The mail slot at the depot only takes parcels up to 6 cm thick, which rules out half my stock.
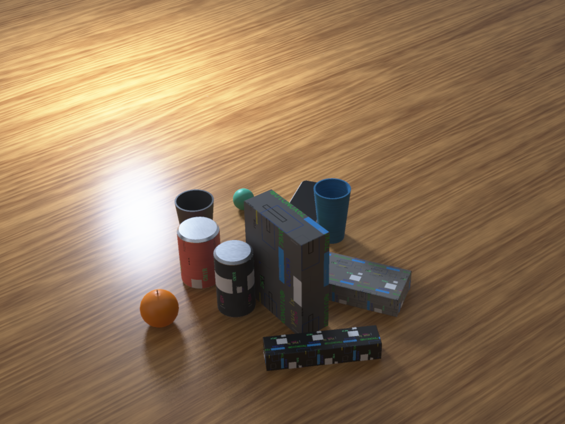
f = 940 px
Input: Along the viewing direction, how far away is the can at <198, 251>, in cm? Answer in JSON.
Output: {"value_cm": 161}
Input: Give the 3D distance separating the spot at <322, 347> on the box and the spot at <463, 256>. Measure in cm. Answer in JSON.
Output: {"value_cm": 38}
